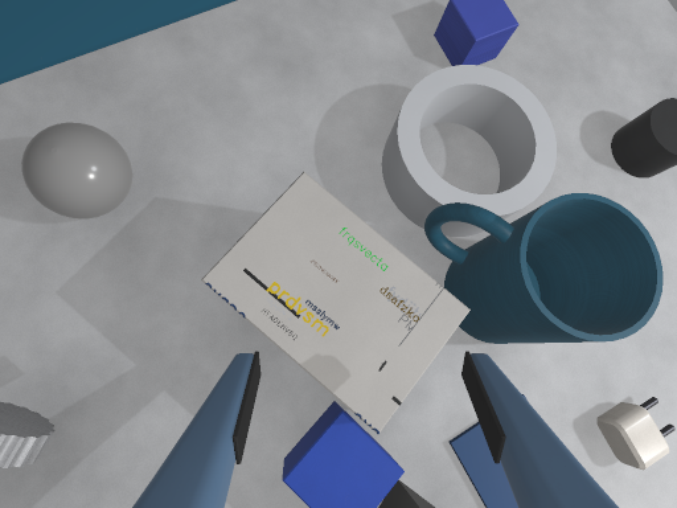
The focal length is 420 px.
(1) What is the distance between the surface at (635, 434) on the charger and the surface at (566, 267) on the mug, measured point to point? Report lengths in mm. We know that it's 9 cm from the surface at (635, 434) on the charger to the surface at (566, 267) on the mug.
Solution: 90 mm
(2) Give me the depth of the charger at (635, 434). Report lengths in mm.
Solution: About 212 mm
